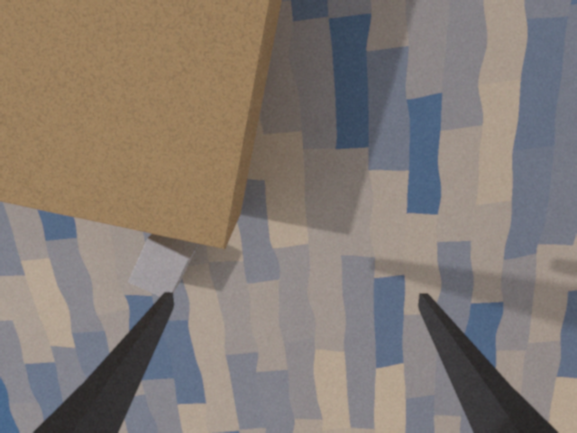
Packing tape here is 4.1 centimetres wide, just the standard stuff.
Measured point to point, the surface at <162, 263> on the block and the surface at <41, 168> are 7.3 centimetres apart.
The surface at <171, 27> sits 15.1 centimetres from the camera.
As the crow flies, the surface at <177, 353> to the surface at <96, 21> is 18.9 centimetres.
